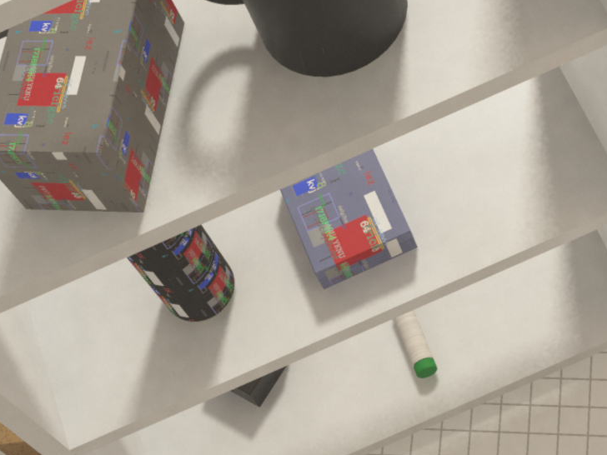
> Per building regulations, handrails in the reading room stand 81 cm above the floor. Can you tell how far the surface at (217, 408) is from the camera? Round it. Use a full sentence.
The range from the camera to the surface at (217, 408) is 128 cm.
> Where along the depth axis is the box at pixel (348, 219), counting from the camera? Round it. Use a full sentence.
The camera sees the box at pixel (348, 219) at a depth of 105 cm.
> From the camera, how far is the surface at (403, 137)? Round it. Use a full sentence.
The z-distance from the camera to the surface at (403, 137) is 110 cm.
